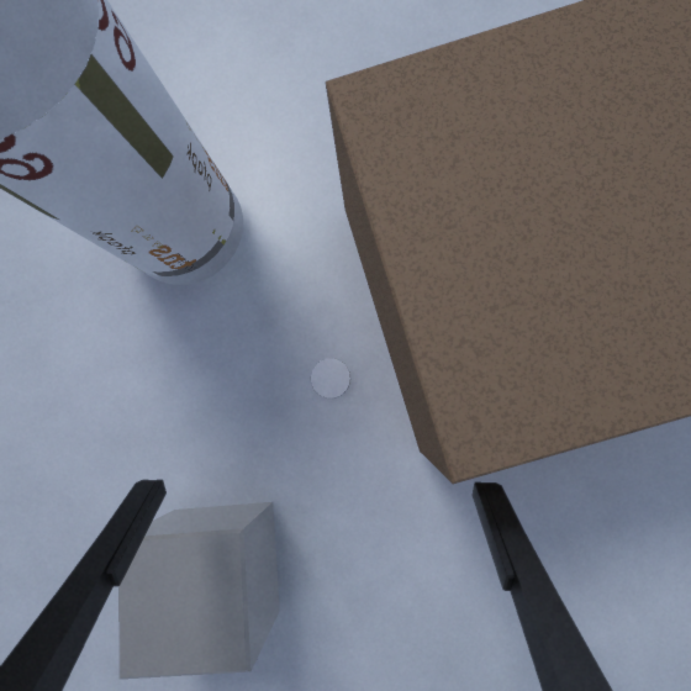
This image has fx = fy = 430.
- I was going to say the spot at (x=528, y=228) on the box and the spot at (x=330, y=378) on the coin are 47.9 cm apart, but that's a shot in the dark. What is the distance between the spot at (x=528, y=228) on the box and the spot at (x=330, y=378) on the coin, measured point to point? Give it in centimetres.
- approx 12 centimeters
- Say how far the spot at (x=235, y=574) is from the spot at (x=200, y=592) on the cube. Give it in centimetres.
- I get 1.5 centimeters.
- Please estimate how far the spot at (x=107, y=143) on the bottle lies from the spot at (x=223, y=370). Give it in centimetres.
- Roughly 12.1 centimeters in a straight line.
